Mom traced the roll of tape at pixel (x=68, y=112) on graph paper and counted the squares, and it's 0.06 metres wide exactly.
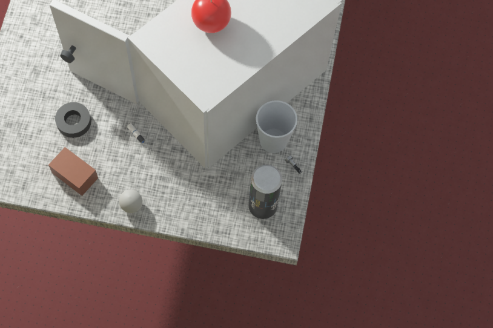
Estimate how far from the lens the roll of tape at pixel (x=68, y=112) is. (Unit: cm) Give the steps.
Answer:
Actual span ~ 6.0 cm (your figure)
Endpoints: (56, 124), (90, 115)
Apparent span = sqrt((90 - 56)**2 + (124 - 115)**2) = 35 px
Focal length ~ 860 px
Depth = focal length * actual span / apparent span = 860 * 6.0 / 35 = 147.4 cm
